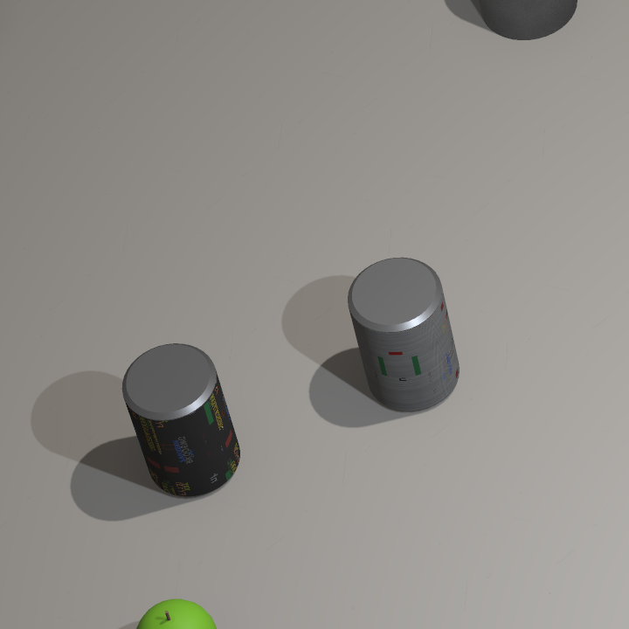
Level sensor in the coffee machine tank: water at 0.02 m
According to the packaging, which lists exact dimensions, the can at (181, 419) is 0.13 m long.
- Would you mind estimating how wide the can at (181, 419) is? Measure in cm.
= 8
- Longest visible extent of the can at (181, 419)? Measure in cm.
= 13
